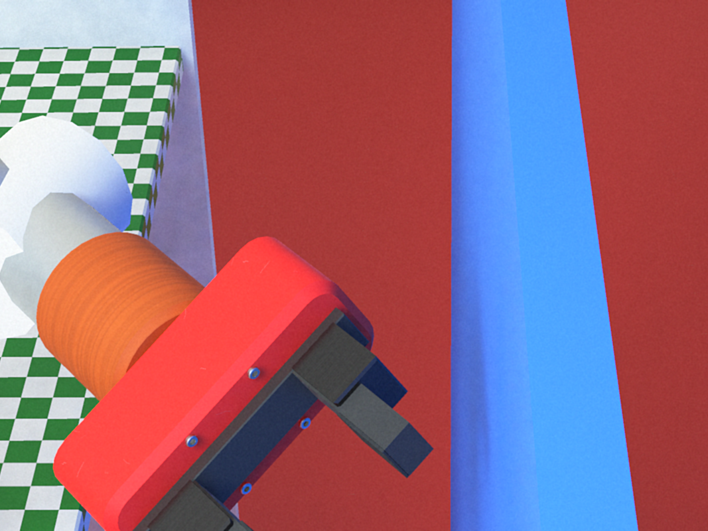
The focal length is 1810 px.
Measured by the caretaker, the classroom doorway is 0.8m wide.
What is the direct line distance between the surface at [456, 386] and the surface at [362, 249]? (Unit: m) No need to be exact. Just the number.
1.1
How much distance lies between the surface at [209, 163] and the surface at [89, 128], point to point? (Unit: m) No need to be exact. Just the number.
1.3
